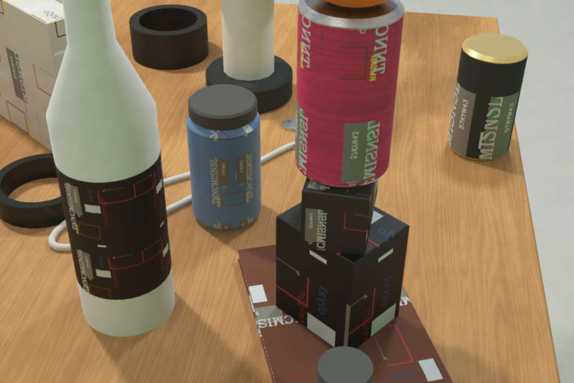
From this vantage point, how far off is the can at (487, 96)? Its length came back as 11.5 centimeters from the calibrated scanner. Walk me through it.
Physical span ~ 11.5 cm, as given
Opposite edges: (473, 159), (498, 33)
Span in pixels = sqrt((498 - 473)**2 + (159 - 33)**2) = 128 px
Focal length ~ 790 px
Distance from the camera = focal length * physical span / span in pixels = 790 * 11.5 / 128 = 71.0 cm
